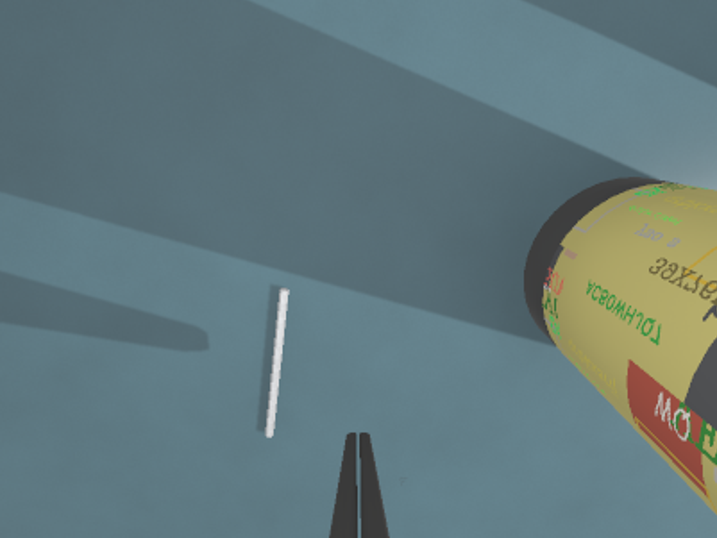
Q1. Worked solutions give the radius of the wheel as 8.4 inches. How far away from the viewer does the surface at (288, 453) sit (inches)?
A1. 6.7 inches.

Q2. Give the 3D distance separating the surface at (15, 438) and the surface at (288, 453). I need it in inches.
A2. 3.9 inches.

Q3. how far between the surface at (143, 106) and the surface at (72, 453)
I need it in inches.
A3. 5.1 inches.

